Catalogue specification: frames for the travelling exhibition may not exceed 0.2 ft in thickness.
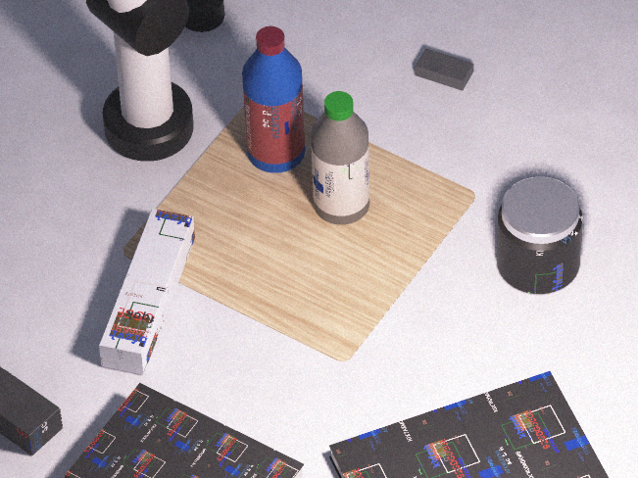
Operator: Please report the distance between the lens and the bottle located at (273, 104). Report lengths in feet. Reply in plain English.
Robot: About 12.8 ft from the camera.
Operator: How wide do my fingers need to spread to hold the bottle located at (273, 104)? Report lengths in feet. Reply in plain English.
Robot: It's about 0.2 ft across.
